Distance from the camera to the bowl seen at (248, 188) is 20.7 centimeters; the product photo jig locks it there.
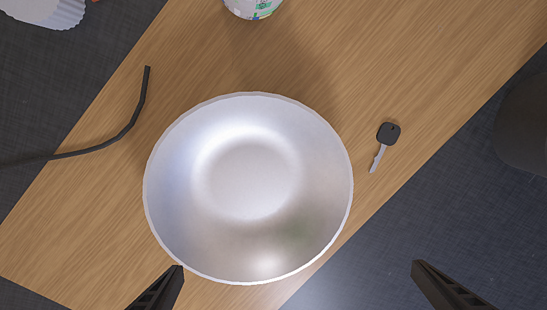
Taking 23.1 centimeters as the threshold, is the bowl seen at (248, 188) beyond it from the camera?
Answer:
no
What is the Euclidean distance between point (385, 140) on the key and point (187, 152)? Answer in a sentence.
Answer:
I get 15.3 centimeters.
